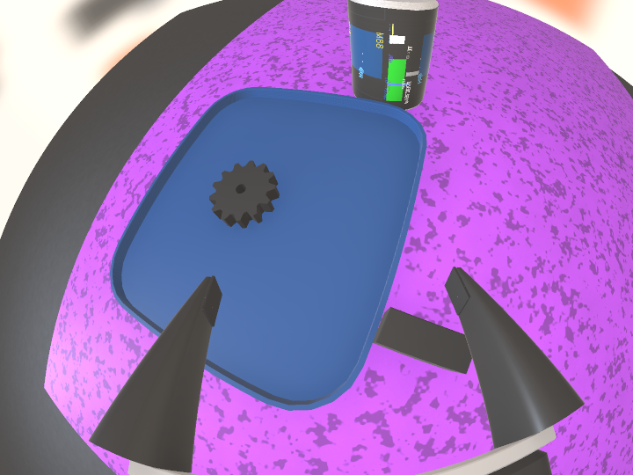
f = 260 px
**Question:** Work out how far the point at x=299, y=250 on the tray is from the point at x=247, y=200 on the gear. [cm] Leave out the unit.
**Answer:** 5.2

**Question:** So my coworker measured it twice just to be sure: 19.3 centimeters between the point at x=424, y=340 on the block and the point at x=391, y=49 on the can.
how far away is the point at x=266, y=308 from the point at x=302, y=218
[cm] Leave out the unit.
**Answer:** 6.4

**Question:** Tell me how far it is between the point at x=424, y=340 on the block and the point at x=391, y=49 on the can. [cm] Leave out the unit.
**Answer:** 19.3

